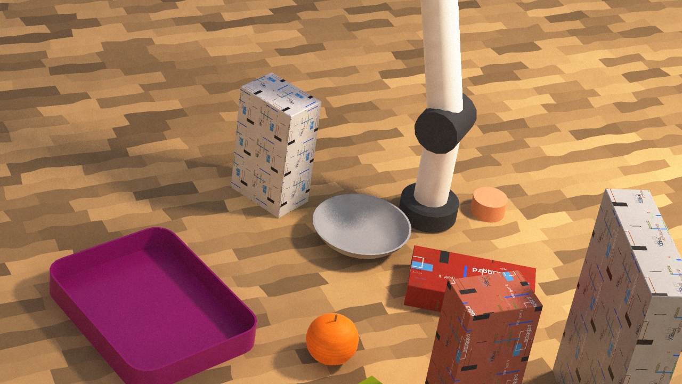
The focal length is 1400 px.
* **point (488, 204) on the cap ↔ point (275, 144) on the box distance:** 1.1 feet
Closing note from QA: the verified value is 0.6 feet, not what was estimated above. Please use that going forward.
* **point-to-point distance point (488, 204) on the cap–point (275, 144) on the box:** 0.6 feet
